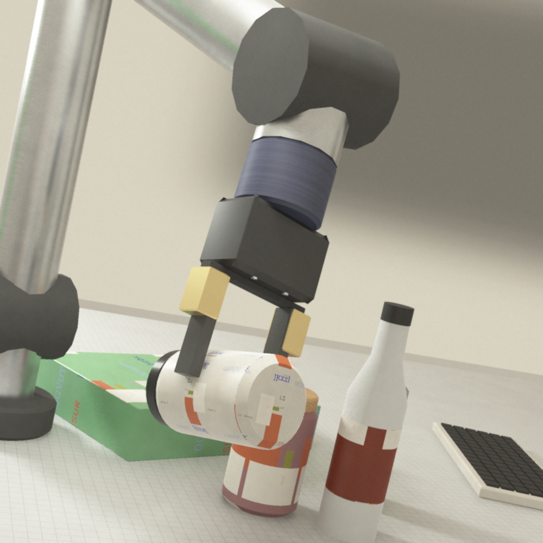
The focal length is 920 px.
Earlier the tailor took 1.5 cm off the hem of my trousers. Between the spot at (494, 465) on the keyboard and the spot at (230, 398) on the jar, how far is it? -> 69.5 cm
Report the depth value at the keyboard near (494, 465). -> 122.6 cm
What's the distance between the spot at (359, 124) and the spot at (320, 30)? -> 8.4 cm
